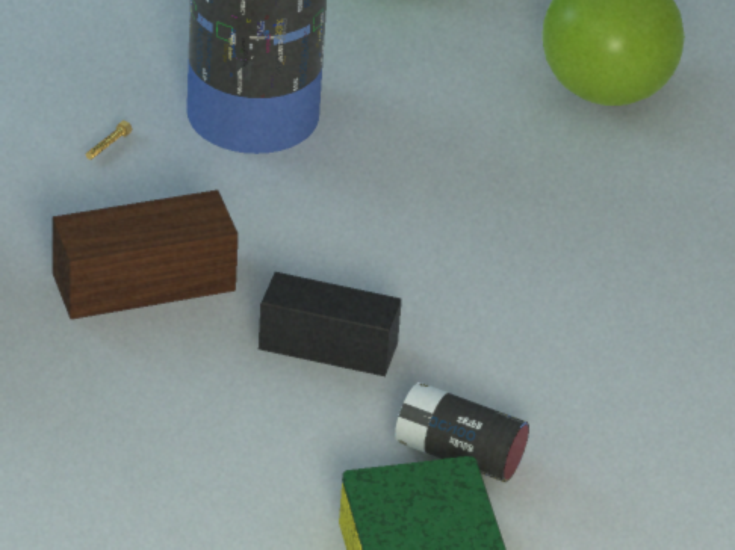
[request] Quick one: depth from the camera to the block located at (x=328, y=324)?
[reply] 1.73m.
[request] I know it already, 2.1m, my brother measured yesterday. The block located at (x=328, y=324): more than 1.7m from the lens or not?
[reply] Yes.
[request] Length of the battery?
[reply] 0.08m.
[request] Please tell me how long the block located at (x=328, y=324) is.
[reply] 0.09m.
